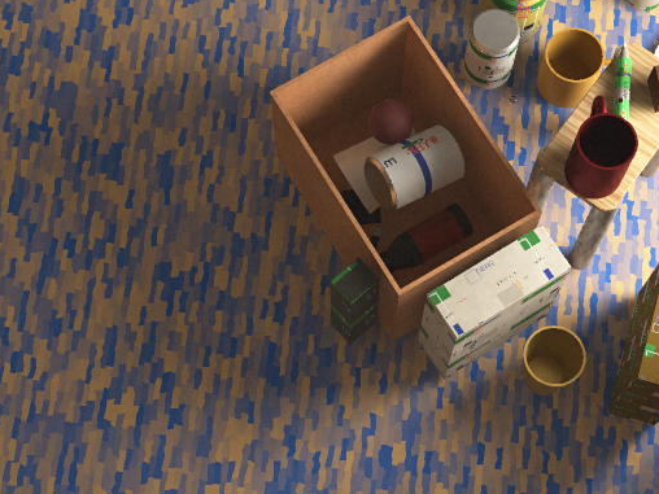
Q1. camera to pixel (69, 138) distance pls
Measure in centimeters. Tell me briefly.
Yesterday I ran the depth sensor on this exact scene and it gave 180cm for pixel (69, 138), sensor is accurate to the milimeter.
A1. The camera is 180cm from pixel (69, 138).

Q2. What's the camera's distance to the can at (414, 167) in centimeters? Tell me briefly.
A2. Depth: 162cm.

